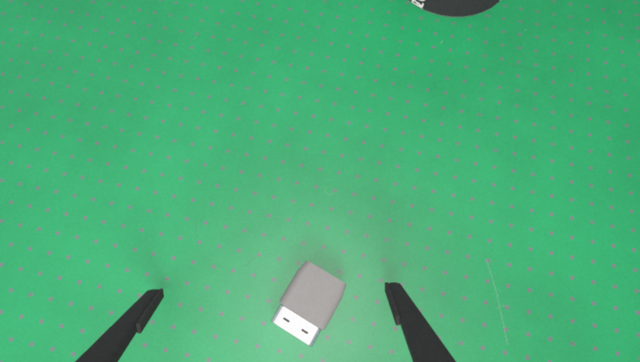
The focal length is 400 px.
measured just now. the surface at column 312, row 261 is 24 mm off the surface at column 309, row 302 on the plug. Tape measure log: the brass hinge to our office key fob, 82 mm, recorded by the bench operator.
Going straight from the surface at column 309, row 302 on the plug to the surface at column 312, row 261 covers 24 mm.
